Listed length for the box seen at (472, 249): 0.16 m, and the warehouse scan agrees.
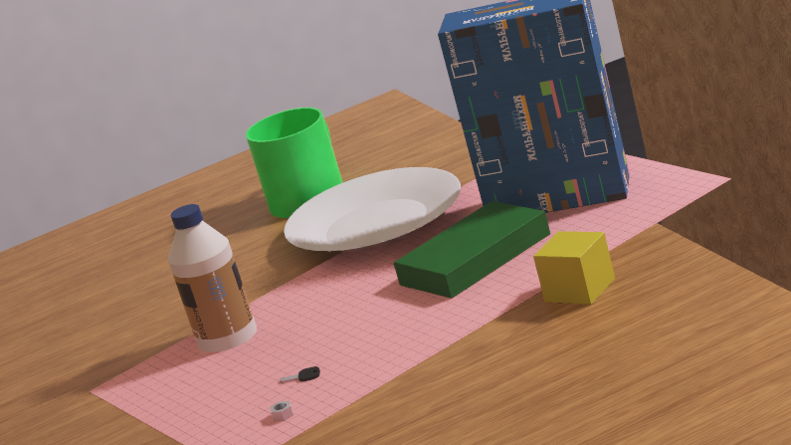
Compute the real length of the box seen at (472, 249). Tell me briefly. From what you told me, 0.16 m.
